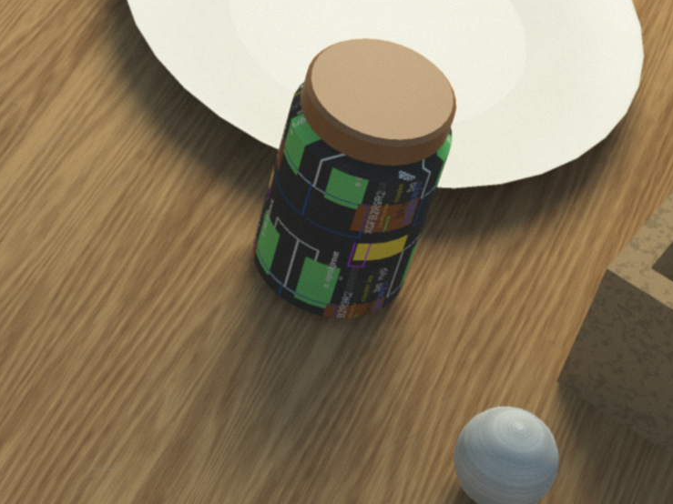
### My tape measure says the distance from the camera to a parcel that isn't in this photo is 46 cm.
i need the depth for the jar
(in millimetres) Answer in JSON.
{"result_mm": 888}

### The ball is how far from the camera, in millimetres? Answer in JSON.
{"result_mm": 871}

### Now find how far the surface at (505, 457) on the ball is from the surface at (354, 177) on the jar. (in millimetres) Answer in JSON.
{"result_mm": 128}

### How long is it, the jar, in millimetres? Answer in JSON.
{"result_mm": 123}

